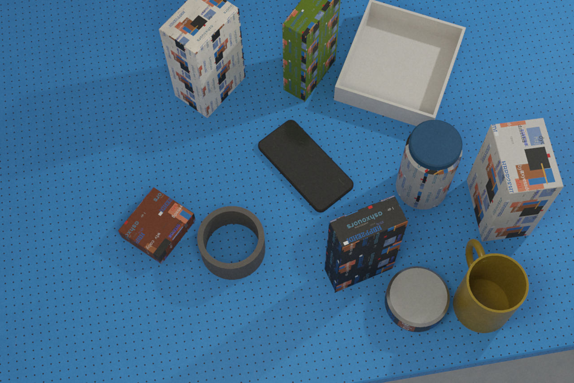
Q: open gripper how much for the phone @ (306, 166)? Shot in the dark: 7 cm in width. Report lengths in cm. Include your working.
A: Depth ≈ 126.8 cm
Edges: (288, 181), (322, 149)
Apparent span = √((322 - 288)² + (181 - 149)²) = 47 px
Focal length ≈ 870 px
True span = depth × apparent span / focal length = 126.8 × 47 / 870 = 6.9 cm
